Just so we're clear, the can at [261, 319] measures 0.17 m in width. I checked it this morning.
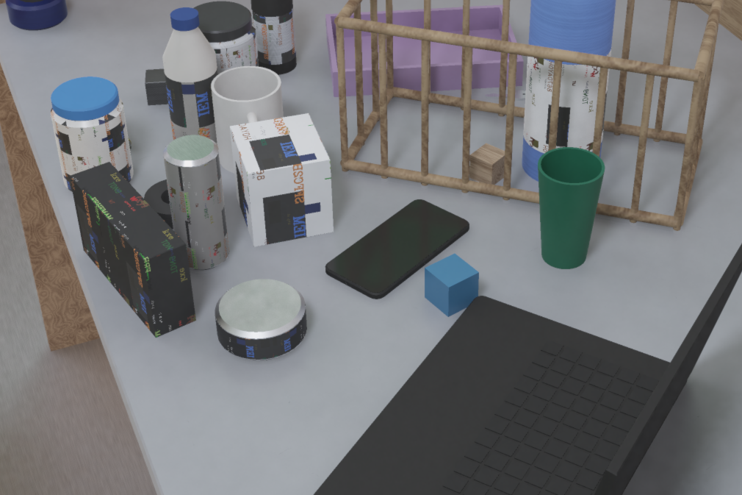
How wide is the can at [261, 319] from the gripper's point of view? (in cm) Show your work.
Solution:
True size = 17.0 cm (given)
So the width is 17.0 cm.
